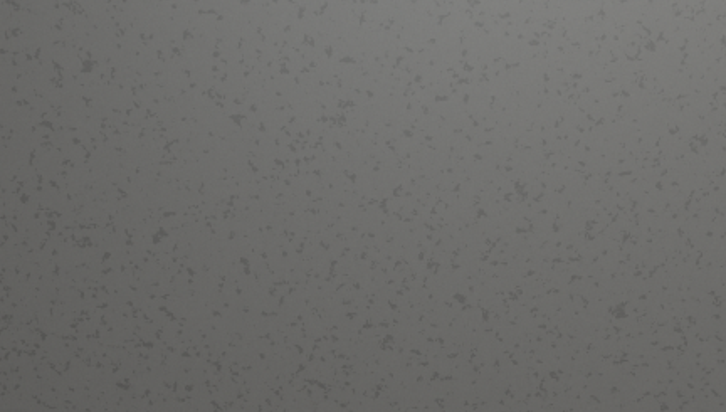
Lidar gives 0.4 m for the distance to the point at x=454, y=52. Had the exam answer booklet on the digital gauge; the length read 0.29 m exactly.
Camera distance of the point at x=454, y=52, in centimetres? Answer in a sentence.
The depth is 40 cm.

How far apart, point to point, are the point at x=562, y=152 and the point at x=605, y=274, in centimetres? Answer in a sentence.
It comes to 5.7 cm.

